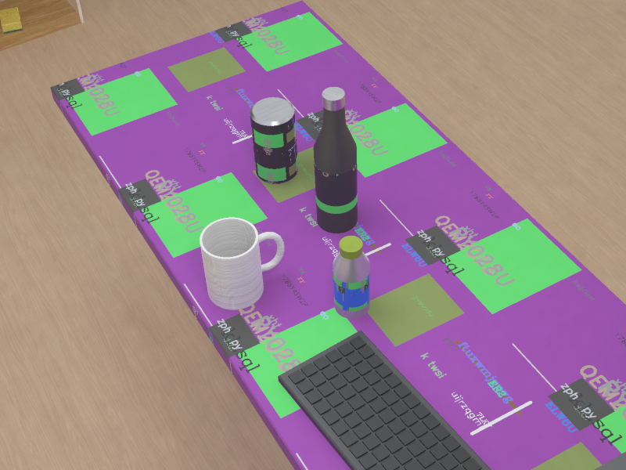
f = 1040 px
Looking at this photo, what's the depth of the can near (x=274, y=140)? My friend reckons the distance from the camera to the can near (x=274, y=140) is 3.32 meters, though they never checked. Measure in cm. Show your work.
Real size ≈ 13.2 cm
Opposite edges: (271, 97), (276, 183)
Size in pixels = √((276 - 271)² + (183 - 97)²) = 86 px
Distance = focal length · real size / size in pixels = 1040 · 13.2 / 86 = 159.6 cm
